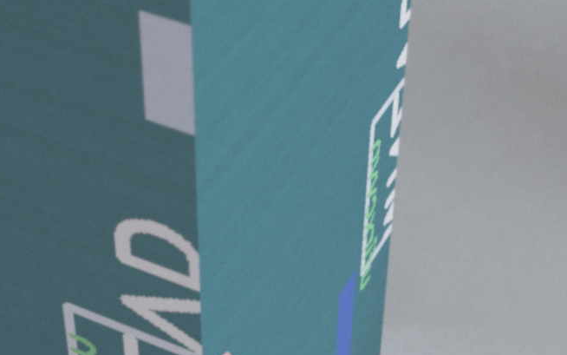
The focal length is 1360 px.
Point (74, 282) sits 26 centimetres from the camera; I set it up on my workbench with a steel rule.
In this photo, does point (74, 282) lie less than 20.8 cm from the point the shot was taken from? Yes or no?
no

